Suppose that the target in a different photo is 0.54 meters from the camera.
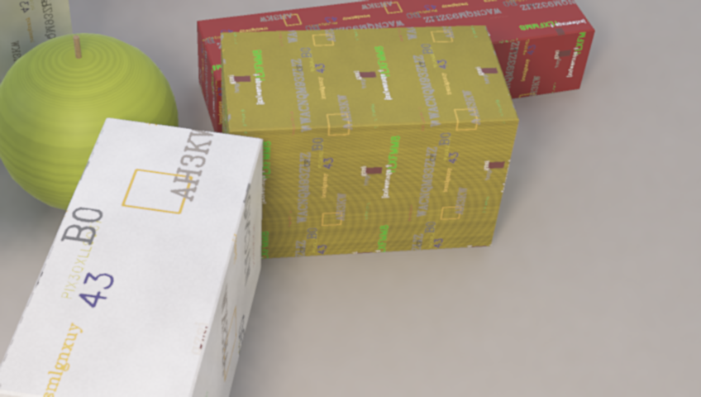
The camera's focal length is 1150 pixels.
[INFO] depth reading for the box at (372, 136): 0.455 meters
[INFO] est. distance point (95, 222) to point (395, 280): 0.145 meters
